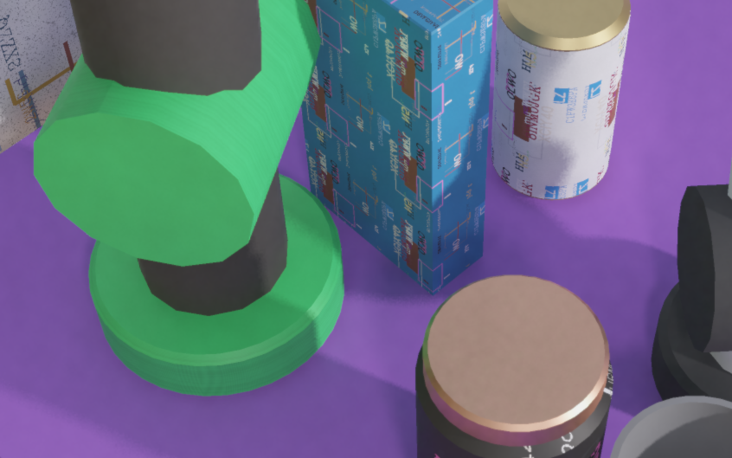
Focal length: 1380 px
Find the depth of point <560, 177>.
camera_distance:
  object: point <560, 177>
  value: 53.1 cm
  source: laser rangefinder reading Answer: The camera is separated from point <560, 177> by 53.1 cm.
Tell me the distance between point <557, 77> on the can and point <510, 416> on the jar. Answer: The segment joining point <557, 77> on the can and point <510, 416> on the jar has a length of 15.9 cm.
